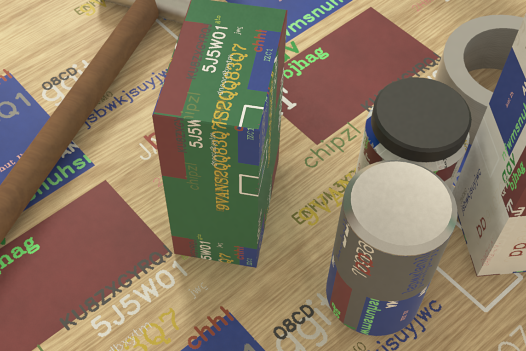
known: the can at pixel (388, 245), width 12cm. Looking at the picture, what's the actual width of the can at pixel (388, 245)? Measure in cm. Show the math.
Physical size = 12.0 cm (your figure)
There's nothing to calculate: the width is 12.0 cm.
